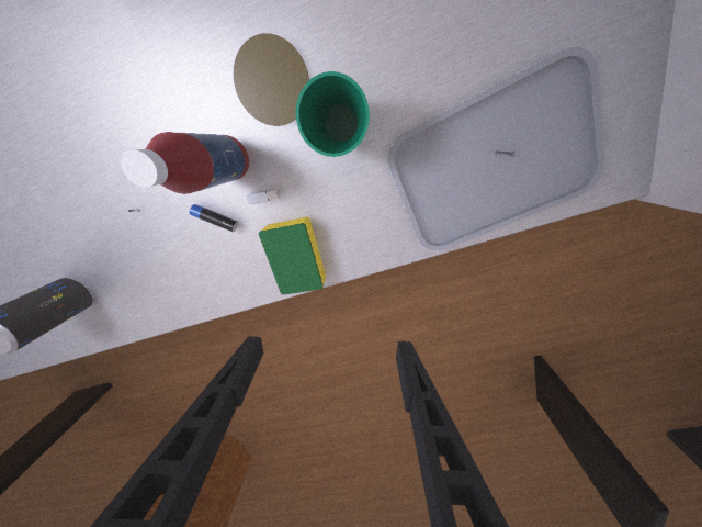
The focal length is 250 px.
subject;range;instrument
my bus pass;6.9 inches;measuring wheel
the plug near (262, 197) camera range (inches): 14
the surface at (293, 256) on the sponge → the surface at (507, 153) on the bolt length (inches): 13
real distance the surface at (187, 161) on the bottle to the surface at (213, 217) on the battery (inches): 6
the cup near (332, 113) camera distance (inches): 13
